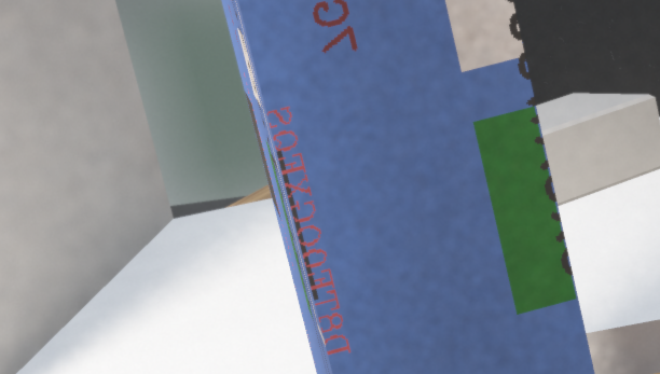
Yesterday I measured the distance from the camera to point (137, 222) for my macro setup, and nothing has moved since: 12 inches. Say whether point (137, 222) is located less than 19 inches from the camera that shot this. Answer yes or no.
yes
